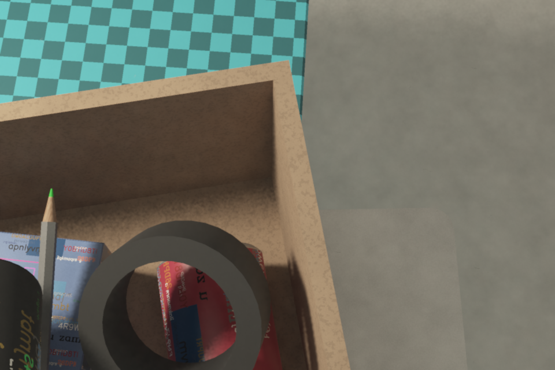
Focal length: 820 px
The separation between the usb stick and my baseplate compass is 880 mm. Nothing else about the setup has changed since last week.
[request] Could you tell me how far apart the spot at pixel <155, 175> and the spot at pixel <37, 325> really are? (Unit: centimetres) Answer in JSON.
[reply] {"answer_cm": 16.6}
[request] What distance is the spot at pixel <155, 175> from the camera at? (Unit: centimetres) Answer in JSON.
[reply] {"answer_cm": 58.4}
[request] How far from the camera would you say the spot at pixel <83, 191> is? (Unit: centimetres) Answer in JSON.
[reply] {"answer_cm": 58.9}
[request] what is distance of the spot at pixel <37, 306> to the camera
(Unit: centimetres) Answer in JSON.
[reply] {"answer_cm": 45.7}
